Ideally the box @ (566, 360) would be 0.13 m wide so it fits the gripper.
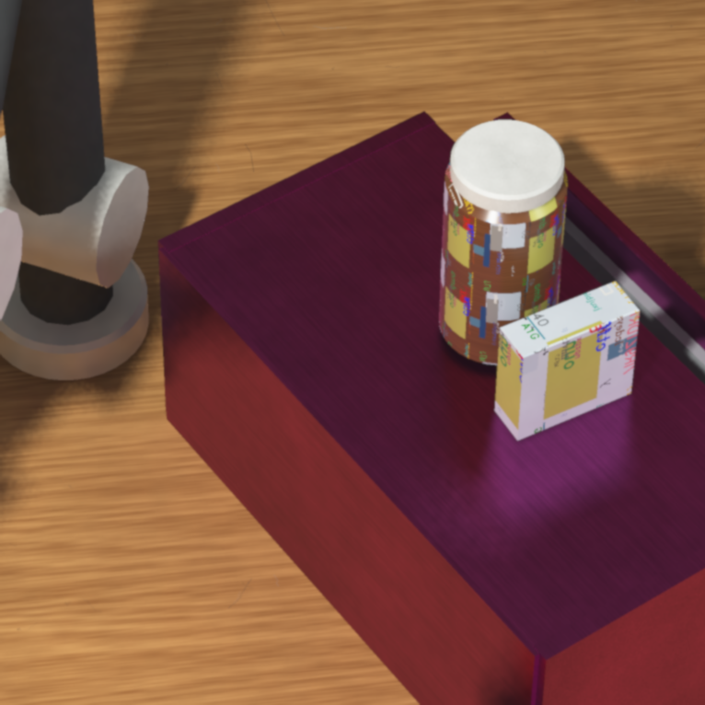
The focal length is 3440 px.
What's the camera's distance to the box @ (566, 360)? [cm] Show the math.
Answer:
Physical span ≈ 9.4 cm
Edge pixels: (496, 389), (637, 330)
Apparent span = √((637 - 496)² + (389 - 330)²) = 153 px
Distance = focal length · physical span / apparent span = 3440 · 9.4 / 153 = 211.3 cm
